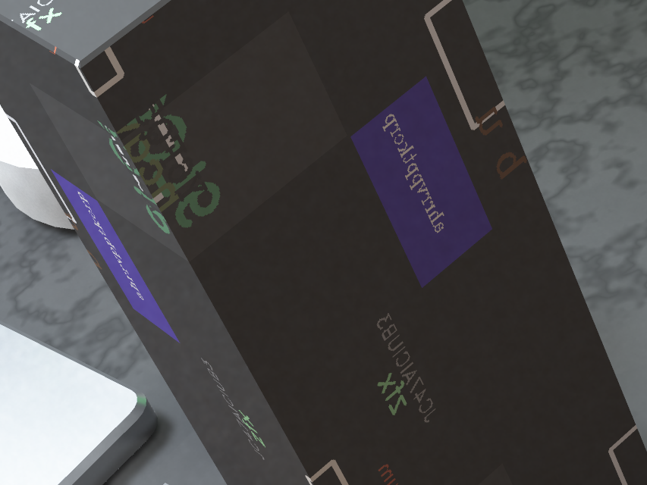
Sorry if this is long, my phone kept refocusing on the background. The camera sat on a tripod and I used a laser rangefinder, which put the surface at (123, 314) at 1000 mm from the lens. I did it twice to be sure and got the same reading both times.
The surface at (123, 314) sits 1000 mm from the camera.
